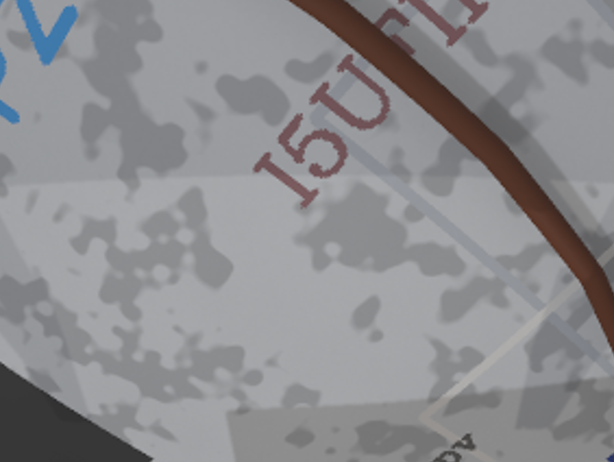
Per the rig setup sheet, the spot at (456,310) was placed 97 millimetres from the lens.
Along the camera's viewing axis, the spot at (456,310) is 97 millimetres out.
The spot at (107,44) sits 82 millimetres from the camera.
